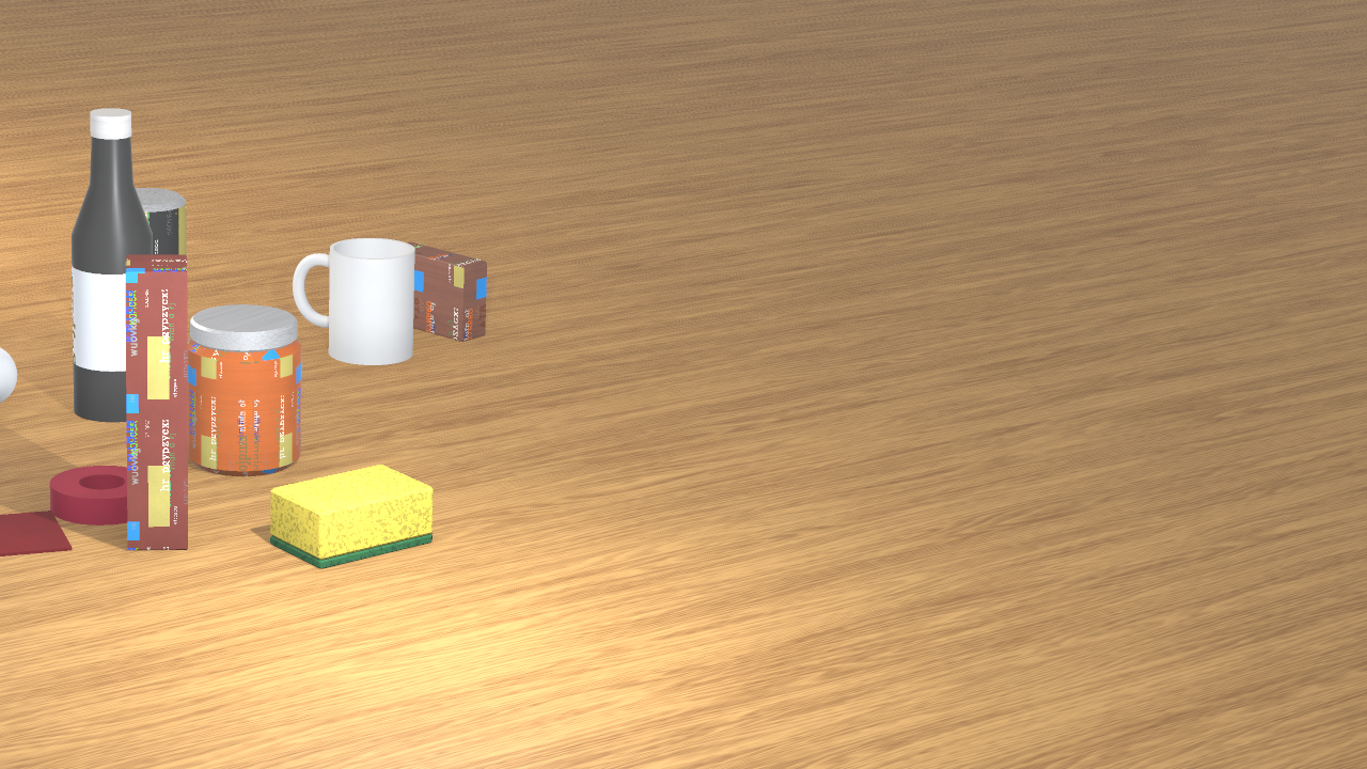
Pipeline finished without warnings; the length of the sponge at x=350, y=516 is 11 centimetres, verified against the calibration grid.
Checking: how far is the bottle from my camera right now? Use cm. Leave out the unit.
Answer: 229
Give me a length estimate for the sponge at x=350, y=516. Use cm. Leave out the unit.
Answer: 11
